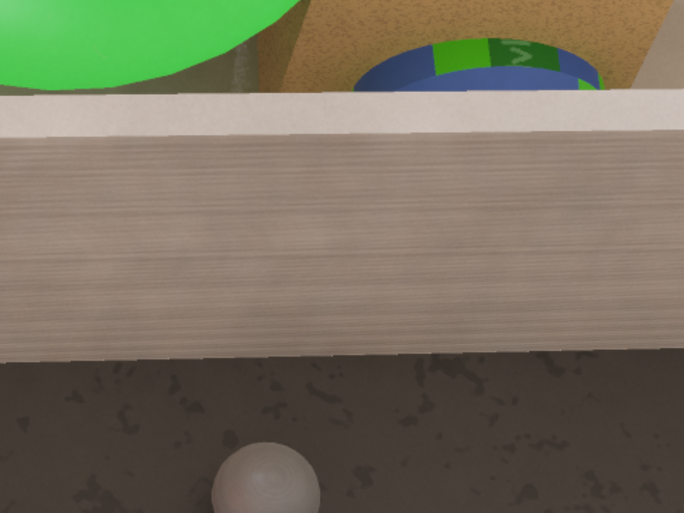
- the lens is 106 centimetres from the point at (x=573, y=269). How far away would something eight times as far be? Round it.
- It works out to 848 centimetres.
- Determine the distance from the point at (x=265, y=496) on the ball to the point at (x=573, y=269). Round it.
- The 3D distance between the point at (x=265, y=496) on the ball and the point at (x=573, y=269) comes to 9 centimetres.
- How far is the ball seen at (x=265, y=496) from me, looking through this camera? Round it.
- The ball seen at (x=265, y=496) is at a depth of 105 centimetres.
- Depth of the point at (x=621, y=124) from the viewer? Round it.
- The depth of the point at (x=621, y=124) is 100 centimetres.
